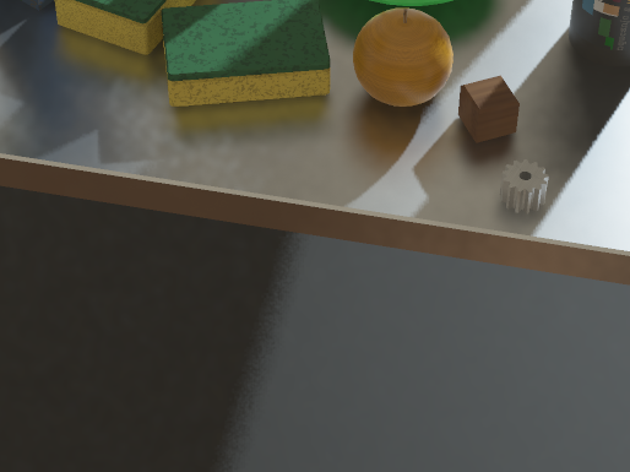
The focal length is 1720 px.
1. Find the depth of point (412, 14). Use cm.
109.7 centimetres
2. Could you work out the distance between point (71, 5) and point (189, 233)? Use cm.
108.5 centimetres
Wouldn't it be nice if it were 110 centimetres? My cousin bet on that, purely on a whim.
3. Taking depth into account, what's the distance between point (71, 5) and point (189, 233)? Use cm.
108.5 centimetres
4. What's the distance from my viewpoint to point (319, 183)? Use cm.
107.6 centimetres
